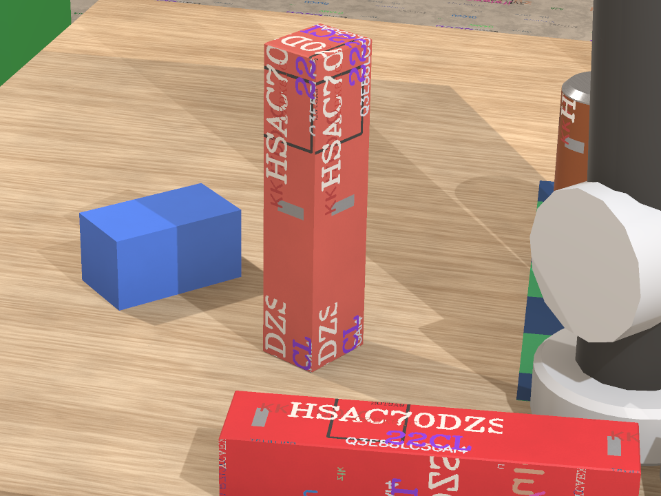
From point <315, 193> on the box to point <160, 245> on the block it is 151 millimetres.
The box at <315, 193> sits 1018 millimetres from the camera.
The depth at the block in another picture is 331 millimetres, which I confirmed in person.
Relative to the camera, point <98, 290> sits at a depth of 1151 millimetres.
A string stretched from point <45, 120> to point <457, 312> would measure 425 millimetres.
